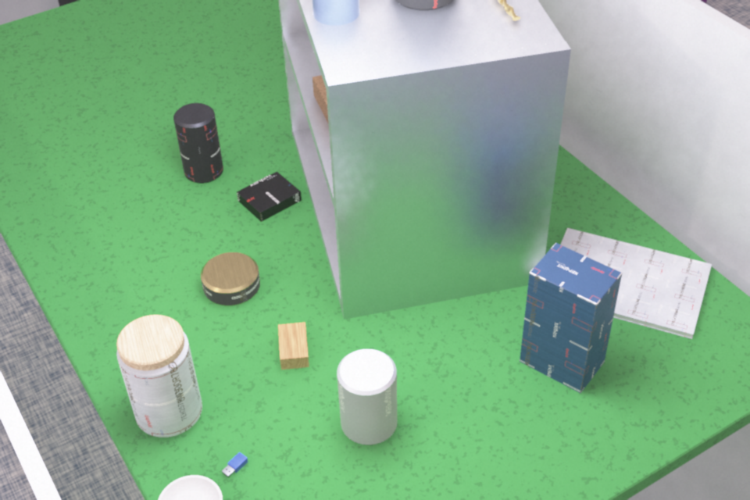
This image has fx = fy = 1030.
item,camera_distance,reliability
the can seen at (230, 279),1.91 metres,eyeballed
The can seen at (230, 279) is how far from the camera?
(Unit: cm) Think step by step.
Actual size ≈ 8.4 cm
Edges: (201, 283), (258, 275)
Size in pixels = √((258 - 201)² + (283 - 275)²) = 58 px
Depth = focal length × actual size / size in pixels = 1030 × 8.4 / 58 = 149.2 cm
